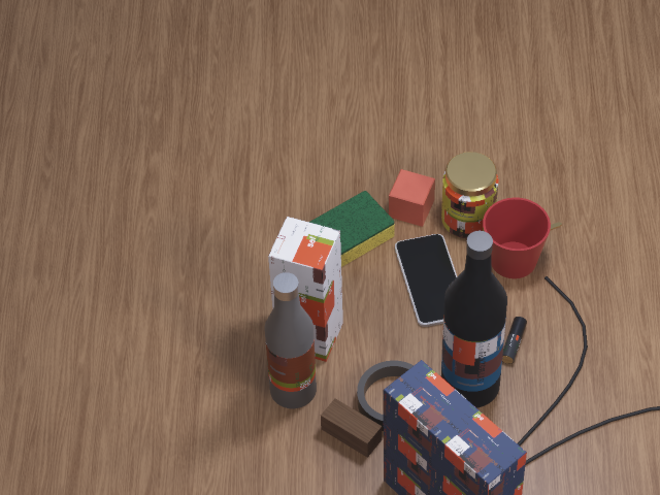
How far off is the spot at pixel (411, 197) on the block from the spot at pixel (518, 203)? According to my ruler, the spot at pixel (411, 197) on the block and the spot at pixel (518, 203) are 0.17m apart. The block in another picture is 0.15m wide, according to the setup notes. 0.17m.
